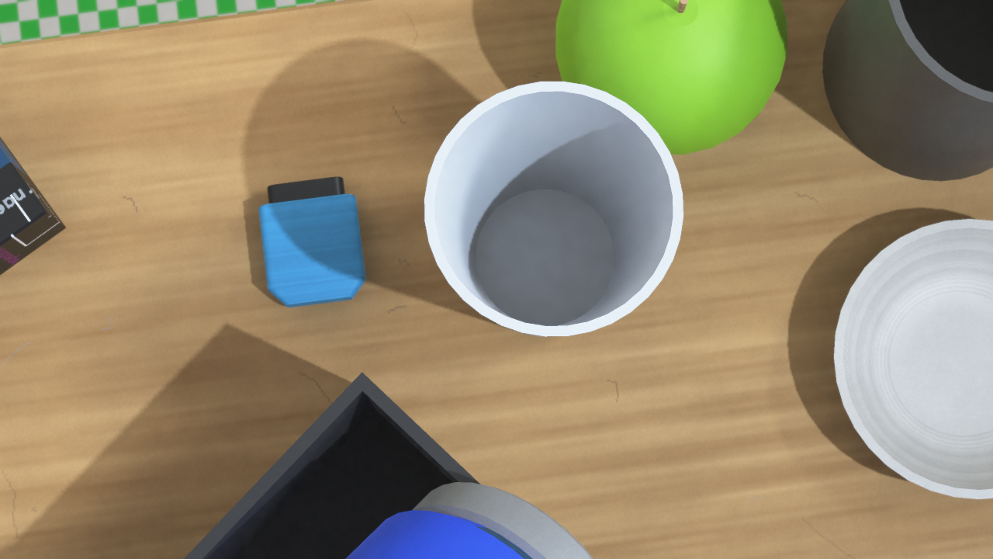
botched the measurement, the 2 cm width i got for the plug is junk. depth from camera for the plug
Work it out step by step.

Physical size ≈ 3.3 cm
Edges: (263, 248), (360, 236)
Size in the image = √((360 − 263)² + (248 − 236)²) = 98 px
Focal length ≈ 1980 px
Distance = focal length × physical size ÷ size in the image = 1980 × 3.3 ÷ 98 = 66.7 cm
